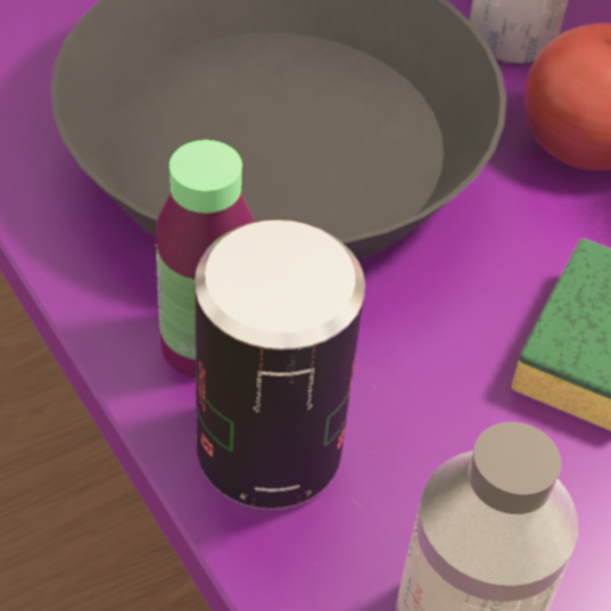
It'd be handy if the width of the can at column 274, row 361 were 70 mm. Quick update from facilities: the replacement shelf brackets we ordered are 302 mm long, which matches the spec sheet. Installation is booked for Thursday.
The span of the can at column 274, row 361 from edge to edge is 64 mm.
